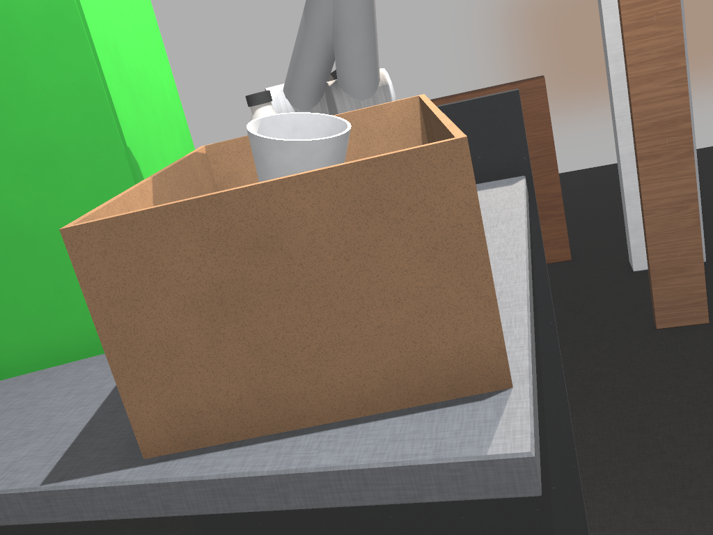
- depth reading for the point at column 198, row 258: 44.6 cm.
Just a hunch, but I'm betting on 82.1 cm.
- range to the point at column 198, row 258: 44.6 cm.
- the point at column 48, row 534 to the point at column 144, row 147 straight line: 173.9 cm.
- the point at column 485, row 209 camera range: 92 cm.
